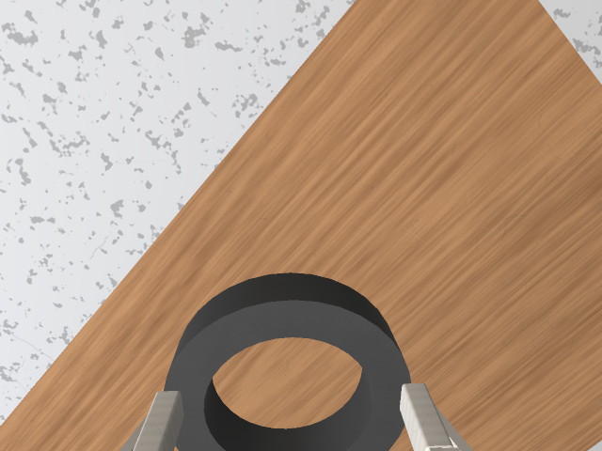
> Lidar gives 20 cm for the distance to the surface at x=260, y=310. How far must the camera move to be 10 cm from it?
That would be 10 cm.
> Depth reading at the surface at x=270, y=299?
It's 20.1 cm away.
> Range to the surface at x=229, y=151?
The depth is 20.2 cm.
